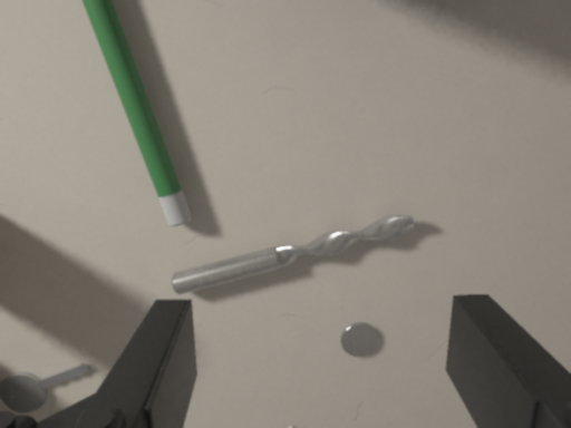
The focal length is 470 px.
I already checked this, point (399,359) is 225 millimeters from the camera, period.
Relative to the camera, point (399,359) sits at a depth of 225 millimeters.
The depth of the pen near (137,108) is 177 millimeters.
